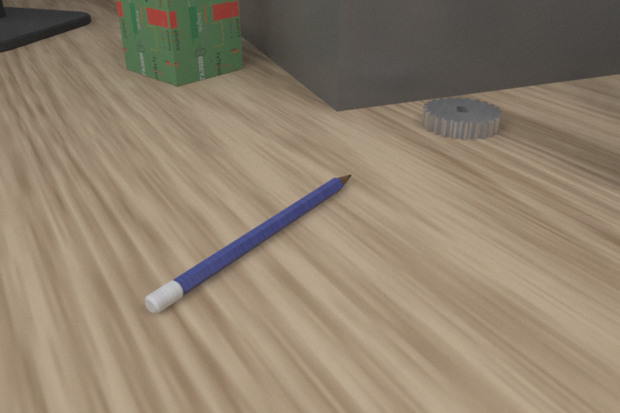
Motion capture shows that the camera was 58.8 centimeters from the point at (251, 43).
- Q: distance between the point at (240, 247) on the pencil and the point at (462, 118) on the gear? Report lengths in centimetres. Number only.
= 19.2
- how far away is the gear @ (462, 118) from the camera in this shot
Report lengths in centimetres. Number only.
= 36.5
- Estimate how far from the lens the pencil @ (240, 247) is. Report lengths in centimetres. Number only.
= 24.2
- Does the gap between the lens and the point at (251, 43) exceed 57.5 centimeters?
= Yes.
